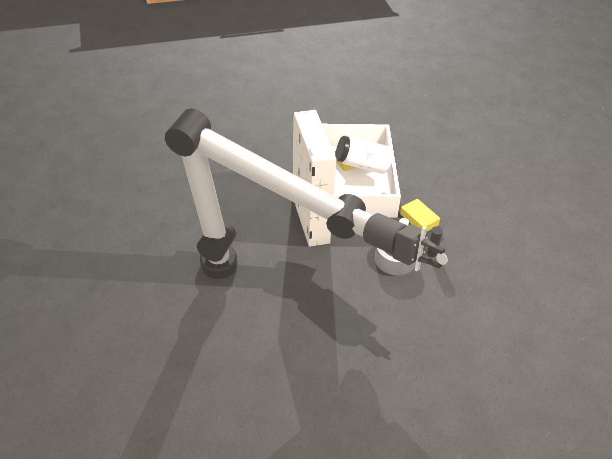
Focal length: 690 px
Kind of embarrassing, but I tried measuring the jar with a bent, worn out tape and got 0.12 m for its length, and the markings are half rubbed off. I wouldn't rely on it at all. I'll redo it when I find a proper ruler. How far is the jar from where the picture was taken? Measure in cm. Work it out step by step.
True span: about 14.8 cm
Edge pixels: (336, 147), (391, 161)
Span in the image = sqrt((391 - 336)^2 + (161 - 147)^2) = 57 px
Depth = focal length * true span / span in the image = 690 * 14.8 / 57 = 179.2 cm
